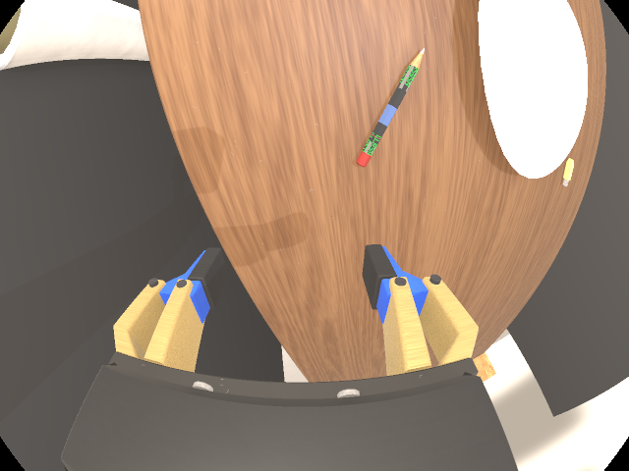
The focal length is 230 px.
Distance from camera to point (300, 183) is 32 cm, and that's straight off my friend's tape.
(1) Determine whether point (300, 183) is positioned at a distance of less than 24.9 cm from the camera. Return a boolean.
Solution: false
